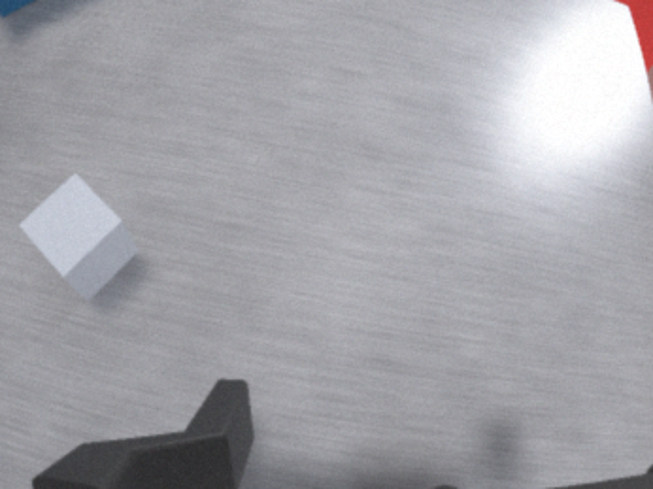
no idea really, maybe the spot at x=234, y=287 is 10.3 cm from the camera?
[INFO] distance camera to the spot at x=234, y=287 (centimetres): 17.3
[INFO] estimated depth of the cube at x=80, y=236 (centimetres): 14.8
